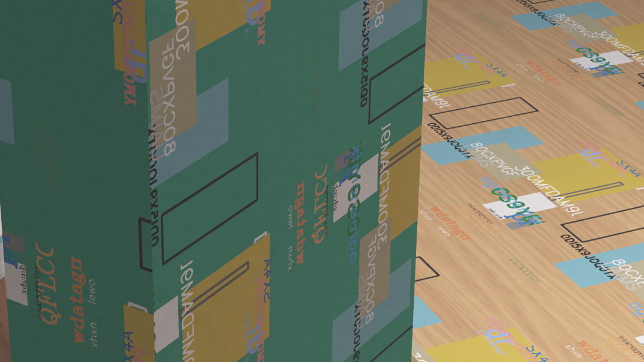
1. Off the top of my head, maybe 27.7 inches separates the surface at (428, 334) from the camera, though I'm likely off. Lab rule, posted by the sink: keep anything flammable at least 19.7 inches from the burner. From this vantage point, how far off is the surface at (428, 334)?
approximately 88 inches
